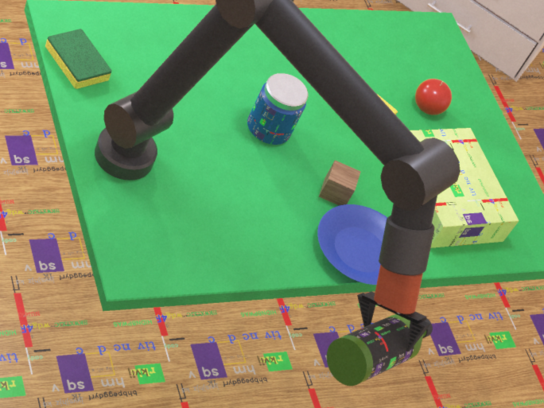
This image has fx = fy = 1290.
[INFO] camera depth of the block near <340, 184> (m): 2.16
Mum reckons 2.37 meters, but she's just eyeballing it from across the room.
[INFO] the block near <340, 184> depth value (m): 2.16
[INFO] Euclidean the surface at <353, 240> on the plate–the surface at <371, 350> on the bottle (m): 0.41
